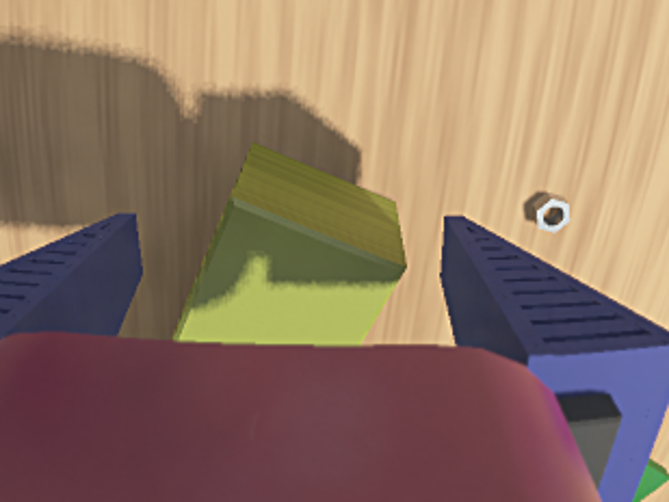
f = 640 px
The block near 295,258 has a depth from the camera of 14.3 centimeters.
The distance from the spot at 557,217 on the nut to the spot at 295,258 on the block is 8.1 centimeters.
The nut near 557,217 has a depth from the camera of 17.7 centimeters.
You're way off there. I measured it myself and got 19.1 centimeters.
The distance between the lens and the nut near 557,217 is 19.1 centimeters.
